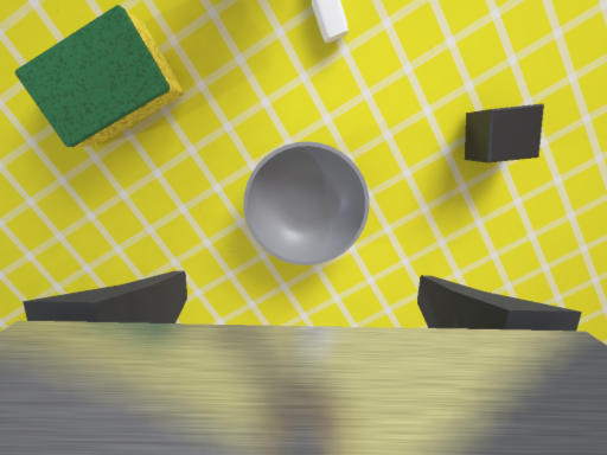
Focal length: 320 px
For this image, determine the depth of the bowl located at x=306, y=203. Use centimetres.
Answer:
26
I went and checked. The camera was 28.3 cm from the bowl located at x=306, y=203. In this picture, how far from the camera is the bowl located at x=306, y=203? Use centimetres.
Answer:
28.3
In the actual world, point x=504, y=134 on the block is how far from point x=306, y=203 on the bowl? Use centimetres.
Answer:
16.1
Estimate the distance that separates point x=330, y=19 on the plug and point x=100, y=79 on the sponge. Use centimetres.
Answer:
17.2
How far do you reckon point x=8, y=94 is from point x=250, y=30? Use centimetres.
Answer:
20.7
